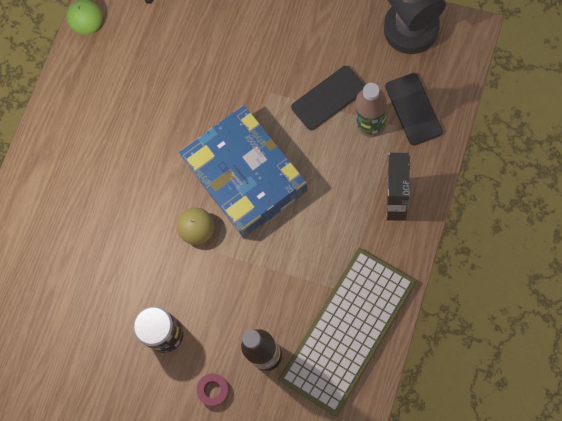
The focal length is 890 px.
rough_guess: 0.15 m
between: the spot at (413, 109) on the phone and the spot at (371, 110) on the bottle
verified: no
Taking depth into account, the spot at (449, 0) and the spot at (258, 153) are 1.21 m apart.
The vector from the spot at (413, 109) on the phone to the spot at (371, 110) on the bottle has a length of 0.16 m.
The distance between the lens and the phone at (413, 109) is 1.82 m.
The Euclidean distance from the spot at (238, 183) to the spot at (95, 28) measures 0.49 m.
